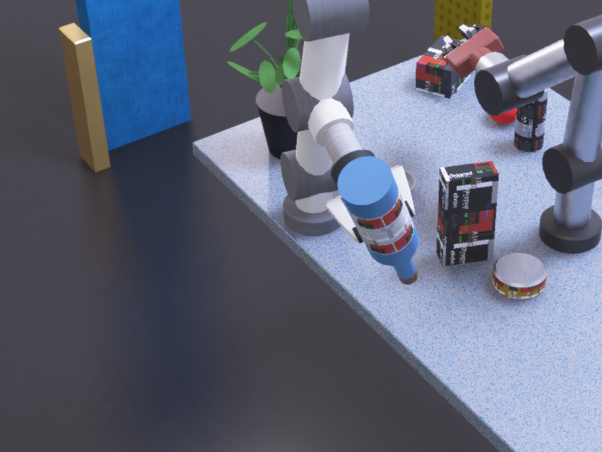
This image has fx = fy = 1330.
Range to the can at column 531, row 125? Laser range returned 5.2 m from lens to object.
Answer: 5.2 m
